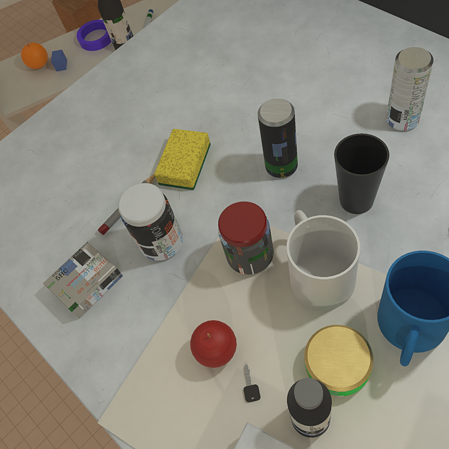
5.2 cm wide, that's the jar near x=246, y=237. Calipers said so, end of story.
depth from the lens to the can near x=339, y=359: 50.3 cm.
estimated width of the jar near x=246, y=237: 5.2 cm.
